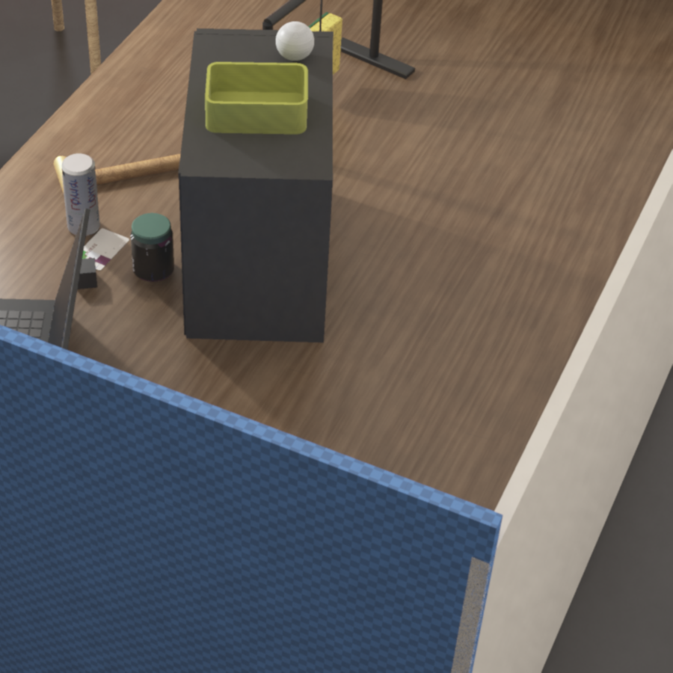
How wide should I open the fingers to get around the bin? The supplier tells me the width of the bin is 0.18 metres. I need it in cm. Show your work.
Physical span ~ 18.0 cm, as given
So the width is 18.0 cm.
